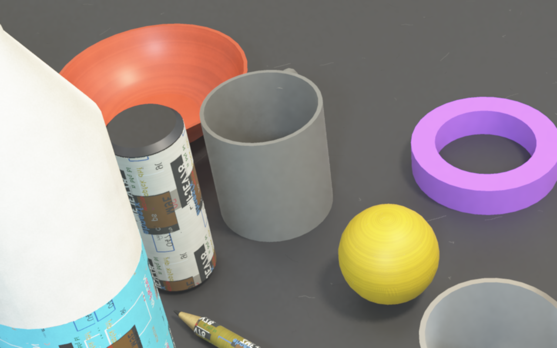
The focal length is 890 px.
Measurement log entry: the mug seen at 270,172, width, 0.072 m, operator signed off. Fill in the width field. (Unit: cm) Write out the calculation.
Actual size = 7.2 cm (from the question)
No estimate is needed, so the answer is 7.2 cm.
